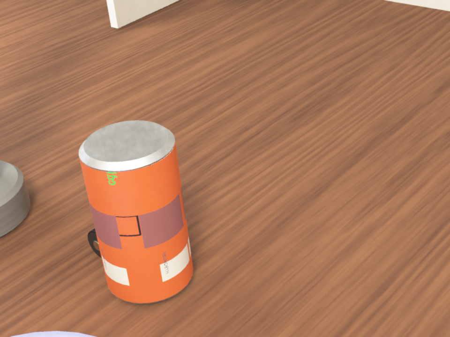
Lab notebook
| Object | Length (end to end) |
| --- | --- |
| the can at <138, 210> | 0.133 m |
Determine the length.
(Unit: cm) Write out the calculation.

Actual size = 13.3 cm, as given
No estimate is needed, so the answer is 13.3 cm.
